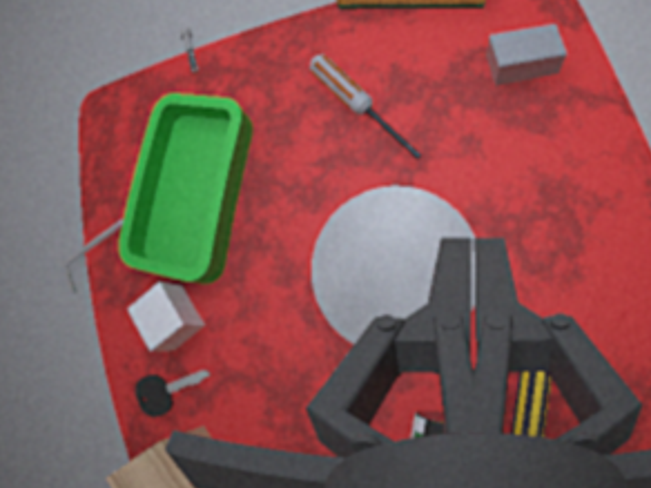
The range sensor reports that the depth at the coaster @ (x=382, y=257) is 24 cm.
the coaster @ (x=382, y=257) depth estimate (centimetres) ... 24
